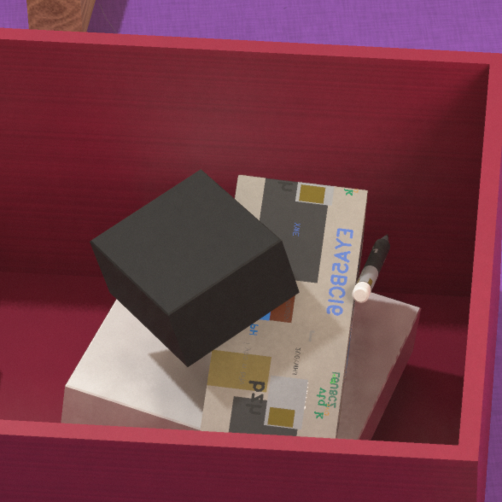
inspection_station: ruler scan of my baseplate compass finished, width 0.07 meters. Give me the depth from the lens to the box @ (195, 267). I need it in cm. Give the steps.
Actual span ~ 8.3 cm
Edge pixels: (129, 310), (261, 222)
Span in pixels = sqrt((261 - 129)**2 + (310 - 222)**2) = 159 px
Focal length ~ 3350 px
Distance from the camera = focal length * actual span / span in pixels = 3350 * 8.3 / 159 = 174.9 cm
